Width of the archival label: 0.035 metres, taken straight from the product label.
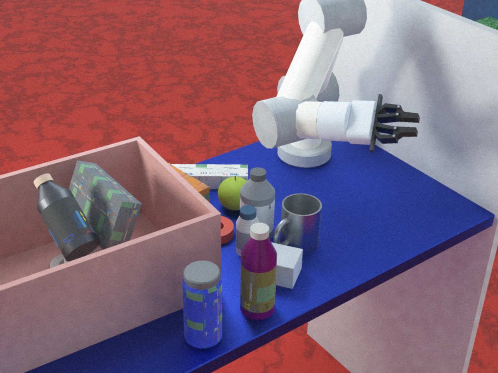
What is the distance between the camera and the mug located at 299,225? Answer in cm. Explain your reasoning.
Real size: about 7.6 cm
Opposite edges: (281, 218), (319, 228)
Apparent size = sqrt((319 - 281)^2 + (228 - 218)^2) = 39 px
Focal length: about 780 px
Depth = focal length * real size / apparent size = 780 * 7.6 / 39 = 152.0 cm
